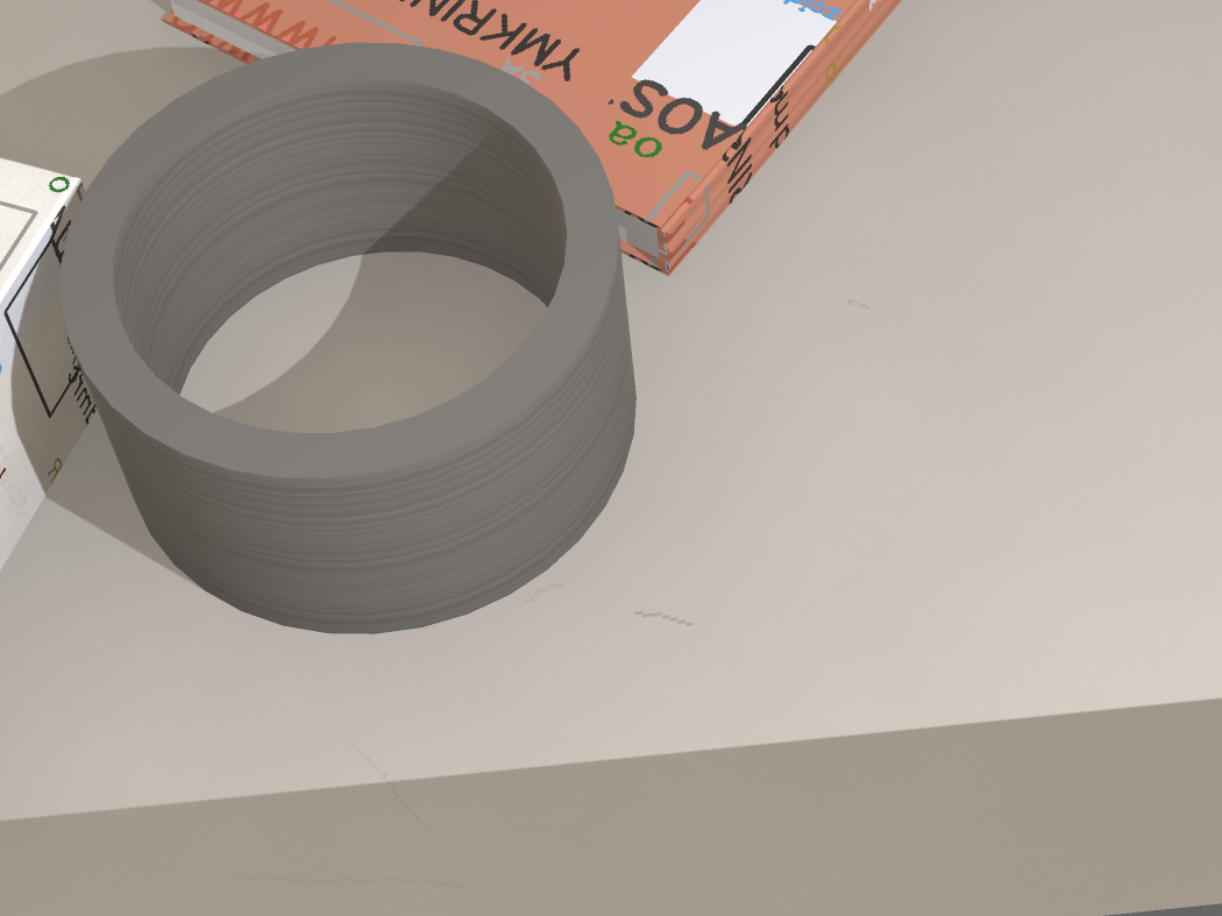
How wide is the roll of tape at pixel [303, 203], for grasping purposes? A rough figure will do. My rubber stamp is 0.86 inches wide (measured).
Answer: 4 inches
